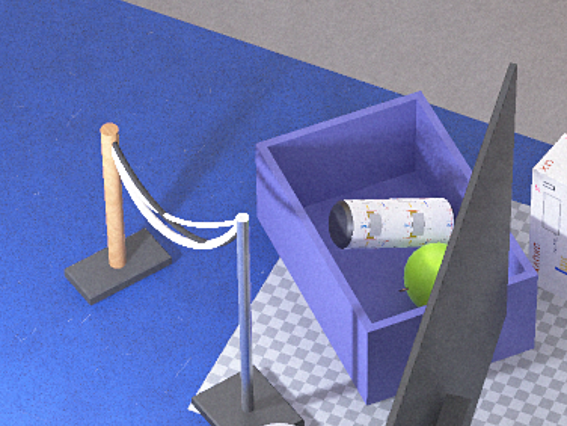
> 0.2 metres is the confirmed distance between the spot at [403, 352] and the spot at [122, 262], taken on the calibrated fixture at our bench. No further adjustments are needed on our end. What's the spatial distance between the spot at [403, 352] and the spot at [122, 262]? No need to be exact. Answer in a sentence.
I get 0.2 metres.
